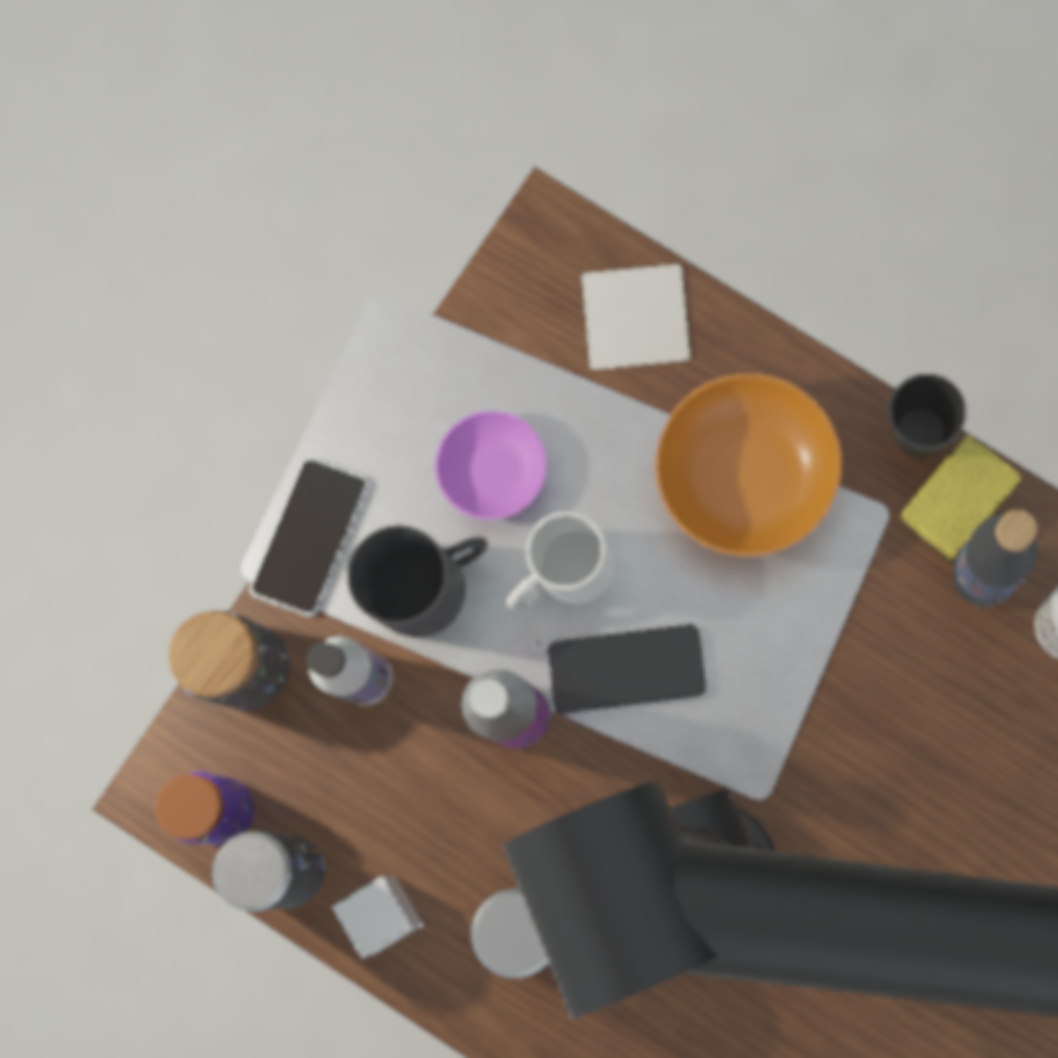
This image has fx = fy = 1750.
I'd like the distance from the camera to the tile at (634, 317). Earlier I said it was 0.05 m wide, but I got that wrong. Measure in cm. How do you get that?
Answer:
True span ≈ 9.3 cm
Opposite edges: (586, 321), (684, 313)
Apparent span = √((684 − 586)² + (321 − 313)²) = 98 px
Distance from the camera = focal length × true span ÷ apparent span = 1750 × 9.3 ÷ 98 = 166.1 cm
